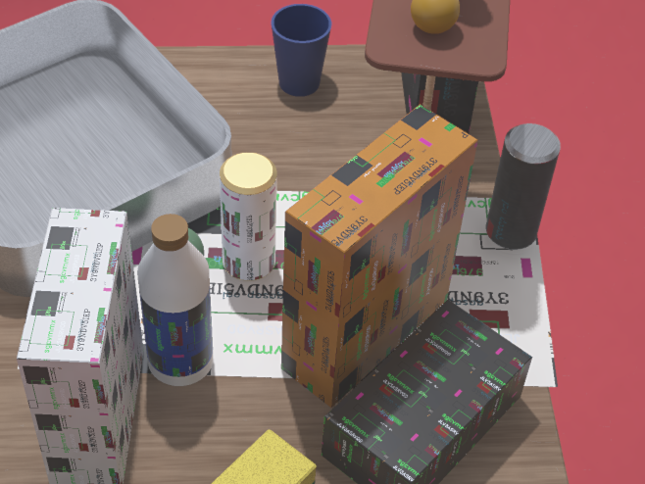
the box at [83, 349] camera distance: 91 cm.
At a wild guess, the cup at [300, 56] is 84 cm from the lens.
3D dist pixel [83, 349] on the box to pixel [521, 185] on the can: 47 cm.
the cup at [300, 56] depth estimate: 133 cm.
